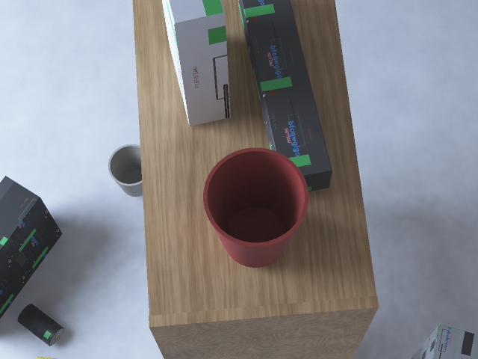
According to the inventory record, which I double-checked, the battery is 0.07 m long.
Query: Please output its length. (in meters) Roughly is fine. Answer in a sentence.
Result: The overall length of the battery works out to 0.07 m.
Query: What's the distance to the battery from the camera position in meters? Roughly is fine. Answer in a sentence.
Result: The battery sits 1.48 m from the camera.
